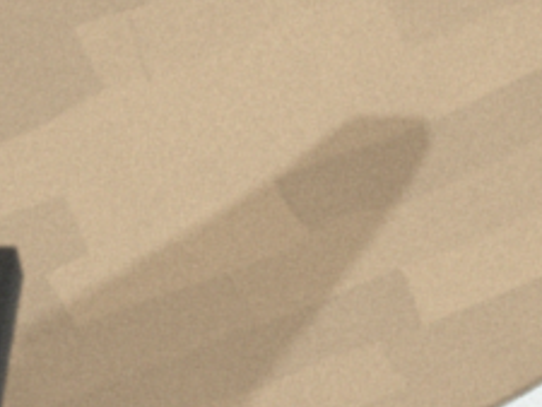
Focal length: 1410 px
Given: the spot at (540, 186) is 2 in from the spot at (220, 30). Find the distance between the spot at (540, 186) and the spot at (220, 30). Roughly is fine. Measured in 3D, the distance from the spot at (540, 186) to the spot at (220, 30) is 2 in.
